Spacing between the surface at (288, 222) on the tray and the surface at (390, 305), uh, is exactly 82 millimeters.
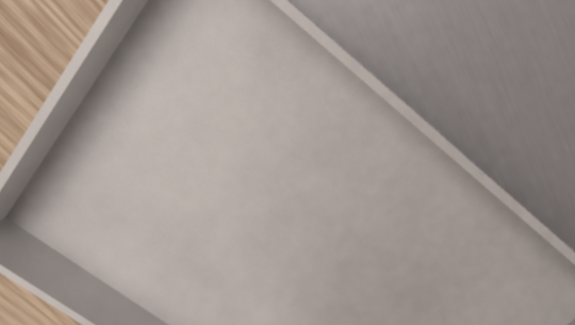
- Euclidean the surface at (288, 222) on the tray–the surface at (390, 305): 82 millimeters.
